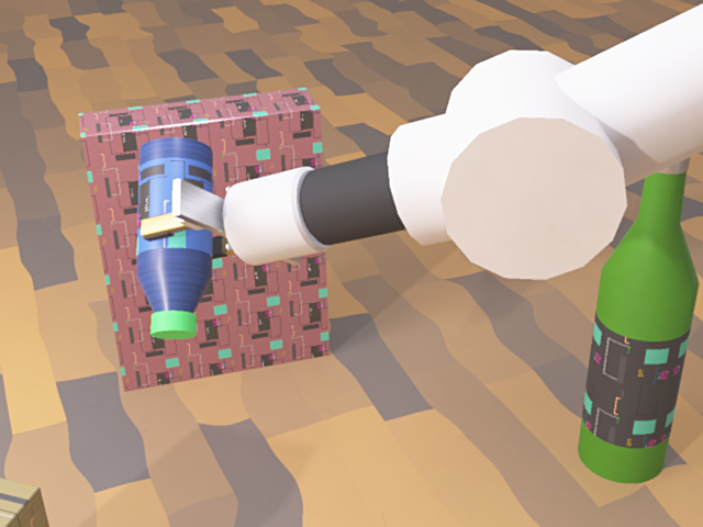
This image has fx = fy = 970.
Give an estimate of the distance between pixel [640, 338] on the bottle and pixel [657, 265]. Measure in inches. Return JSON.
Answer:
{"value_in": 2.5}
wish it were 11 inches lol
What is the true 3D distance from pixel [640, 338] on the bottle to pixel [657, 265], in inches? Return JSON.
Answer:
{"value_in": 2.5}
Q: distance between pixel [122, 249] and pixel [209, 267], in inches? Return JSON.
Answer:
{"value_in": 9.9}
